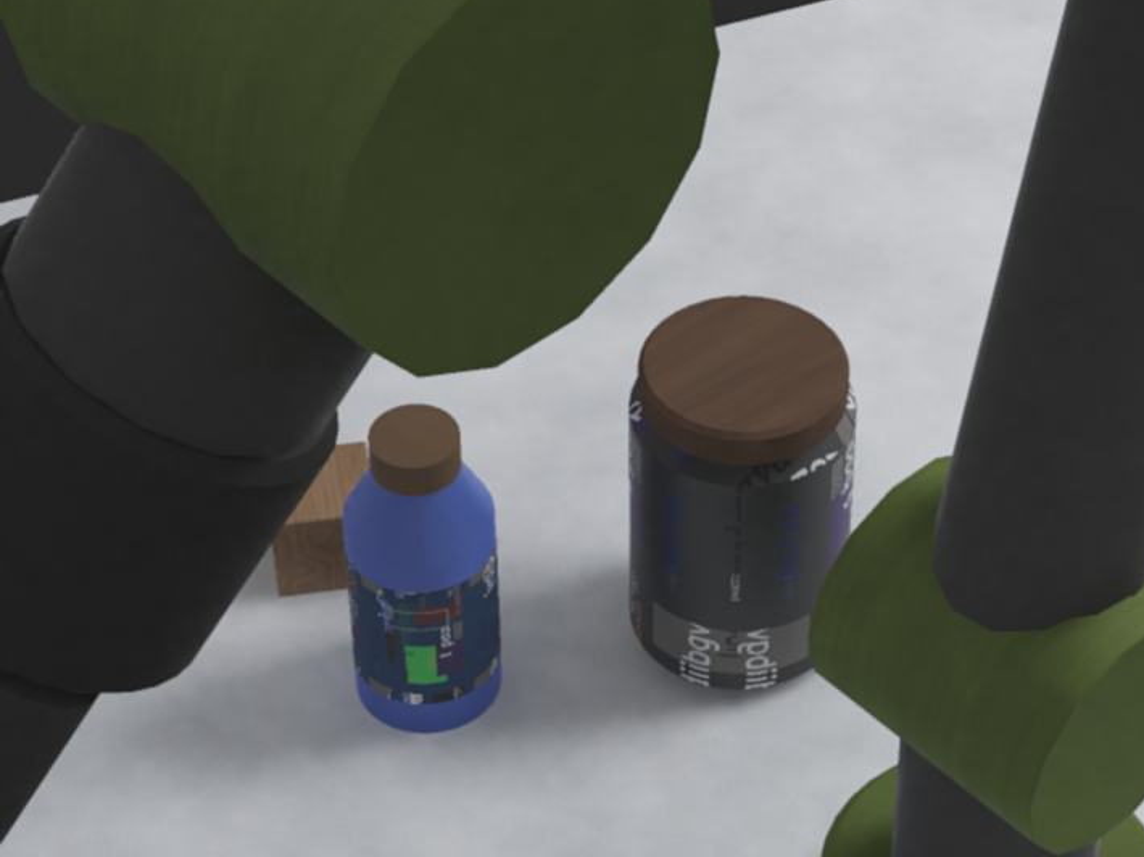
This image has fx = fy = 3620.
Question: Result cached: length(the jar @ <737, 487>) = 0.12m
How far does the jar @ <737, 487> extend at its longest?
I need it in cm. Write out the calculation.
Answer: Real size = 12.0 cm (your figure)
No estimate is needed, so the answer is 12.0 cm.
